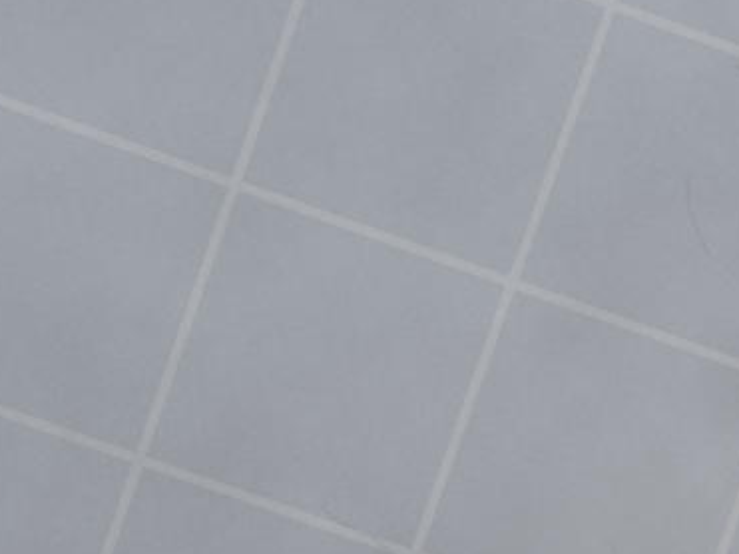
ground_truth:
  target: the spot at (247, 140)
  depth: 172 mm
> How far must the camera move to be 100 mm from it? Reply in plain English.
It works out to 72 mm.
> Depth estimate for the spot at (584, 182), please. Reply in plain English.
It's 168 mm away.
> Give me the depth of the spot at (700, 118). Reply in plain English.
166 mm.
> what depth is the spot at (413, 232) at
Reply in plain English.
Depth: 170 mm.
